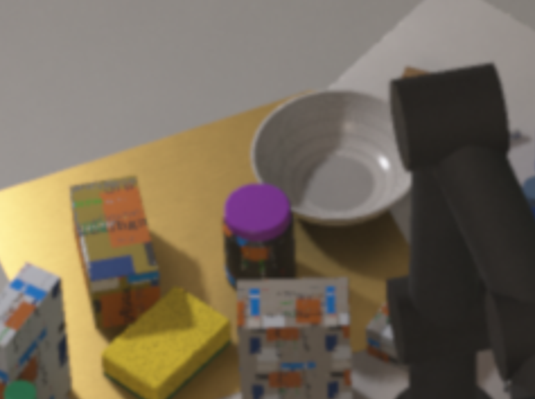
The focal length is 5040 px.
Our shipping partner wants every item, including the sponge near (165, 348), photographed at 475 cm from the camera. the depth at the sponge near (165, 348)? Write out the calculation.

Actual span ≈ 11.8 cm
Opposite edges: (124, 386), (210, 306)
Apparent span = √((210 - 124)² + (386 - 306)²) = 117 px
Distance from the camera = focal length × actual span / apparent span = 5040 × 11.8 / 117 = 508.3 cm
